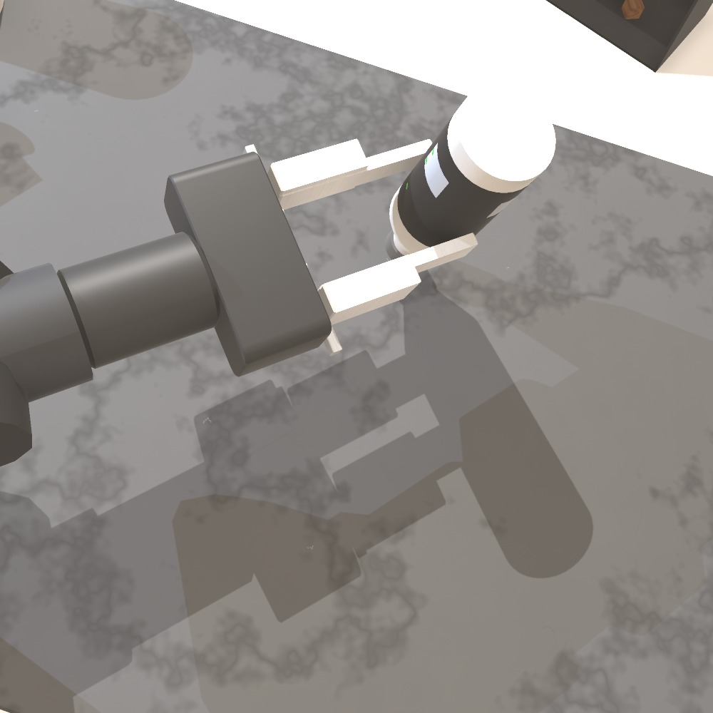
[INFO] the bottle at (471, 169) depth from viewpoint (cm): 47.7
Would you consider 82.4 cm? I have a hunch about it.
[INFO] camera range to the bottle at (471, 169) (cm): 47.7
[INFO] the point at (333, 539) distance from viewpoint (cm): 57.3
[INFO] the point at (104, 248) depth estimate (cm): 63.7
